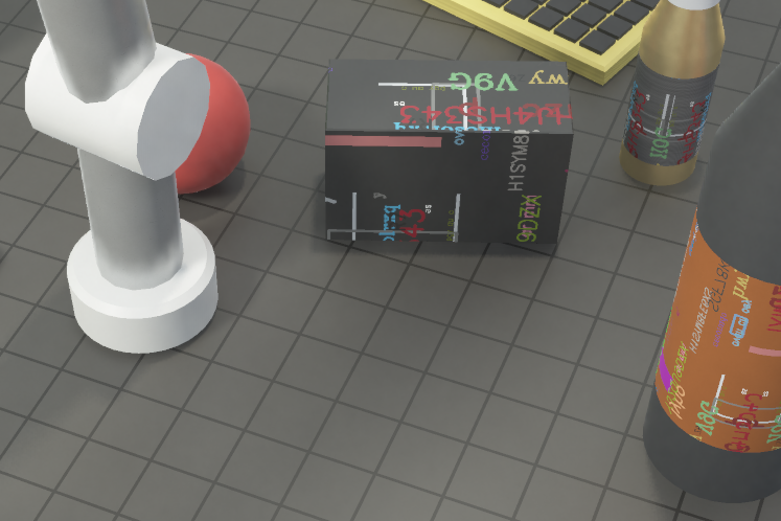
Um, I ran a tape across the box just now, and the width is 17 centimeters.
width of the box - 17 centimeters
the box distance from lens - 107.6 centimeters
